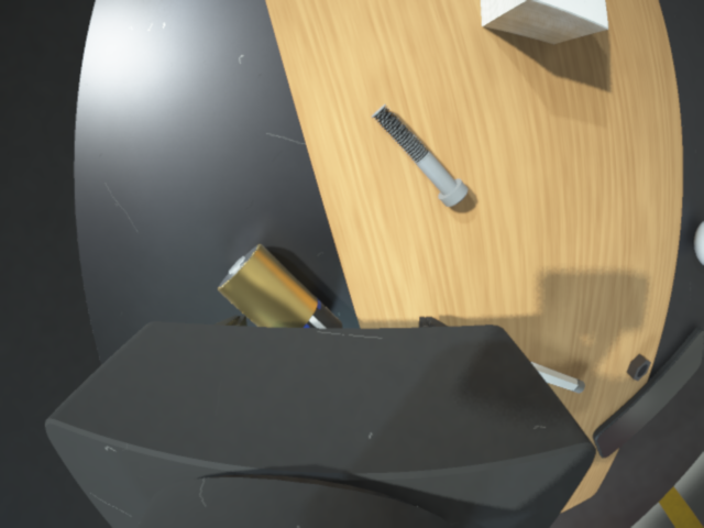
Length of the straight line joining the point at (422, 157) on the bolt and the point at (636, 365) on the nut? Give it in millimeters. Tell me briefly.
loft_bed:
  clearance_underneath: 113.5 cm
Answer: roughly 240 mm
